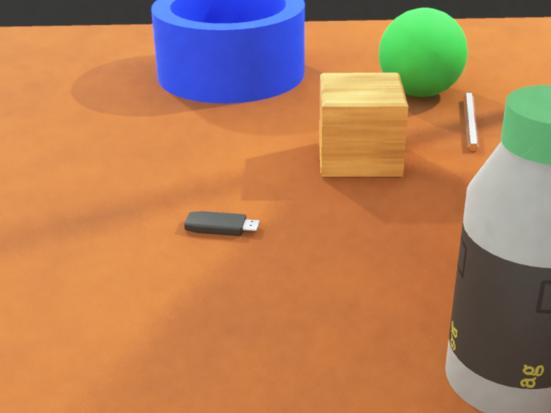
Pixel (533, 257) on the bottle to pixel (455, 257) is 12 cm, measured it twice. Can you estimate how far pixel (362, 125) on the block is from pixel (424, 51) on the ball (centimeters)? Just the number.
9.8
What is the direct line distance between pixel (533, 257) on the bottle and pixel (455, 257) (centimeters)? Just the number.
12
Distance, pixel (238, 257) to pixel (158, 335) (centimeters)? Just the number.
6.2
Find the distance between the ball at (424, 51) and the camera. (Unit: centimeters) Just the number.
49.2
